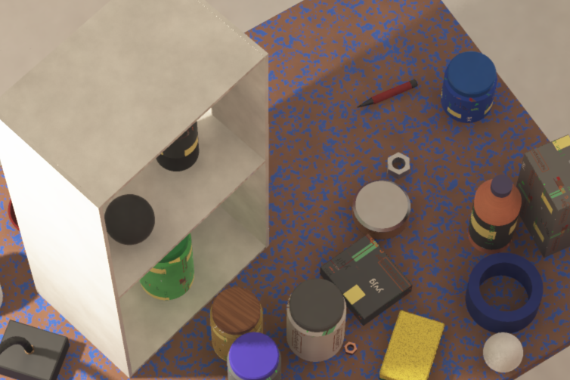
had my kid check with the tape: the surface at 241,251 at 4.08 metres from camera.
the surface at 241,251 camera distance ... 4.08 metres.
